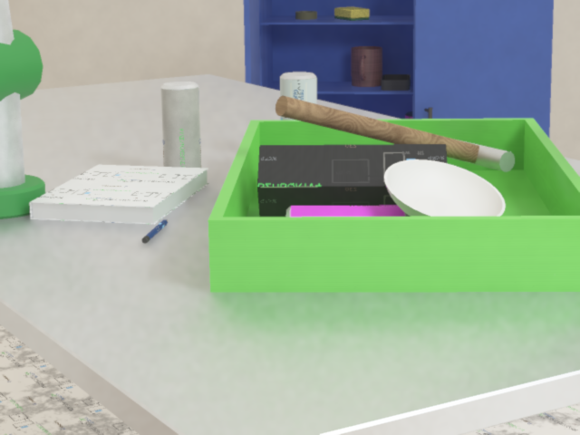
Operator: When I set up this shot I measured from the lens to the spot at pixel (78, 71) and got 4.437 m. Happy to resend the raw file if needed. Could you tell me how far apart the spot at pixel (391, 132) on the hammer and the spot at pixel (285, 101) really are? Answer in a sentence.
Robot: The vector from the spot at pixel (391, 132) on the hammer to the spot at pixel (285, 101) has a length of 0.136 m.
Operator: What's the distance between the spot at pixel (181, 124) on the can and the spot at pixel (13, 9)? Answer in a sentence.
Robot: In the real scene, the spot at pixel (181, 124) on the can and the spot at pixel (13, 9) are separated by 3.016 m, point to point.
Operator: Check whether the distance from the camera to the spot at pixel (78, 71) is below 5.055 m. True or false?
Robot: true
